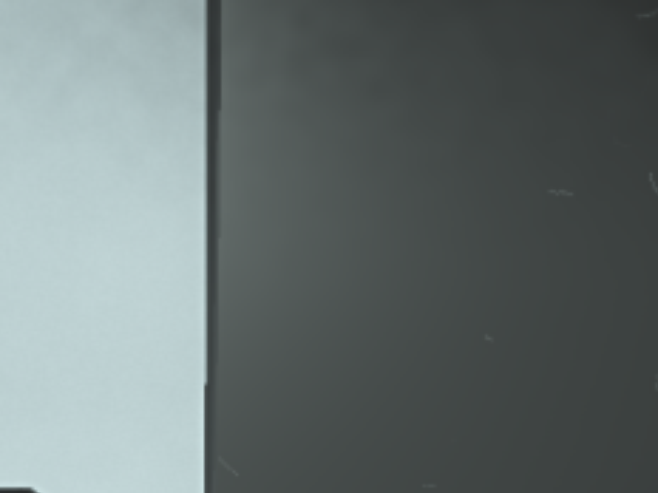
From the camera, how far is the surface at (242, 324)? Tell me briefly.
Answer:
Estimated at 15.9 centimetres.
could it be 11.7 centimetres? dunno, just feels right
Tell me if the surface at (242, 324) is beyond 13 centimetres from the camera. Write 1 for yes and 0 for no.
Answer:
1
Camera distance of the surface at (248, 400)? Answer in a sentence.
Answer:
I'd estimate 16.8 centimetres.
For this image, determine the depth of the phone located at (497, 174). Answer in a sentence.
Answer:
I'd say 14.3 centimetres.
